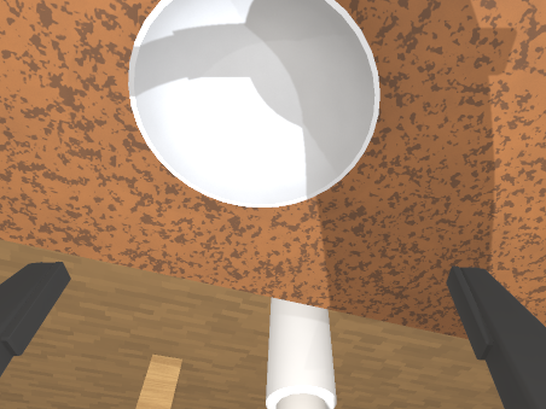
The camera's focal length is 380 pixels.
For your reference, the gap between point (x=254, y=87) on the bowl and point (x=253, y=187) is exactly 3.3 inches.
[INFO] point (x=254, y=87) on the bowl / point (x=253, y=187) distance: 3.3 inches
